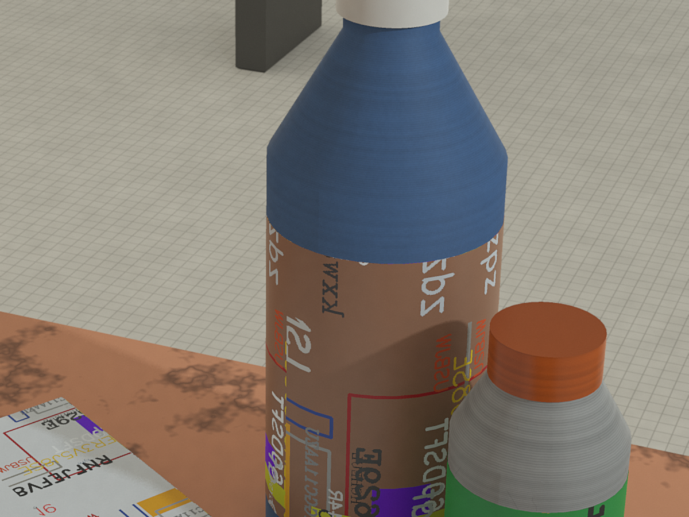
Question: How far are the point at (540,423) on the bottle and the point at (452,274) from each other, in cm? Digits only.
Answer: 5.1

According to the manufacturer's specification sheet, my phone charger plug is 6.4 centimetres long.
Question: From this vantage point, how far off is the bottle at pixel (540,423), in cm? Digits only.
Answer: 47

